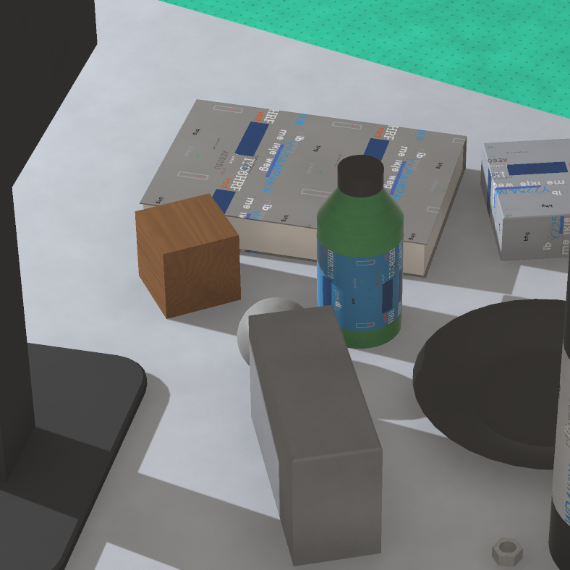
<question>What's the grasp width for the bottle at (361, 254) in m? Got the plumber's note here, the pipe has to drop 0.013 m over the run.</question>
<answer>roughly 0.06 m</answer>
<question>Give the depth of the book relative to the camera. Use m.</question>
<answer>It's 1.7 m away.</answer>
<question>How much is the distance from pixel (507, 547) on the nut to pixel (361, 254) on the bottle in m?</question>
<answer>The distance is about 0.23 m.</answer>
